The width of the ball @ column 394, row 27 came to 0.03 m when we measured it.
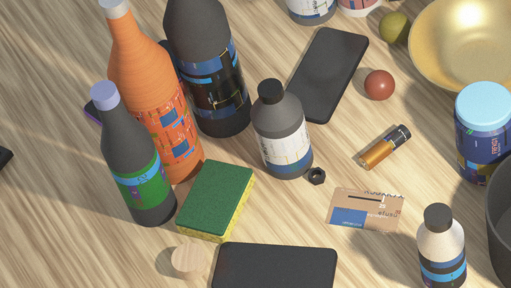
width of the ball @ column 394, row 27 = 0.03 m
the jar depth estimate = 0.97 m
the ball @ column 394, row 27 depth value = 1.12 m
